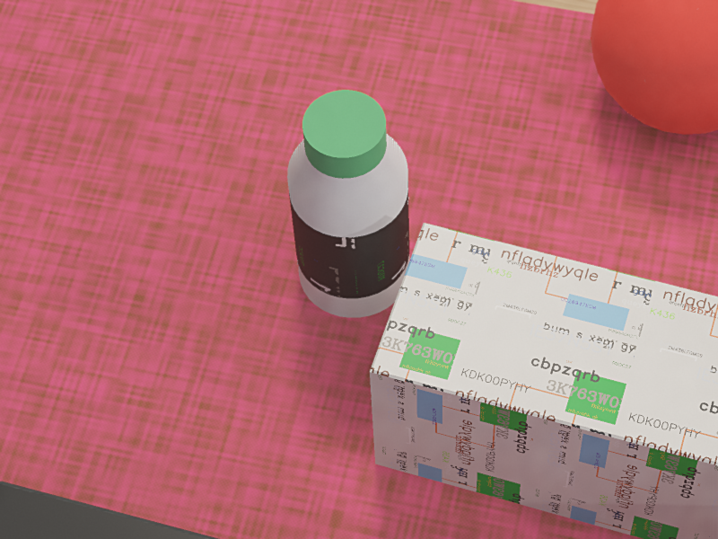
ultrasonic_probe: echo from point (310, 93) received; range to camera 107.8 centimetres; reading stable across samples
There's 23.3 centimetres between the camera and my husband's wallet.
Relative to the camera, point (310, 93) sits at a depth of 107.8 centimetres.
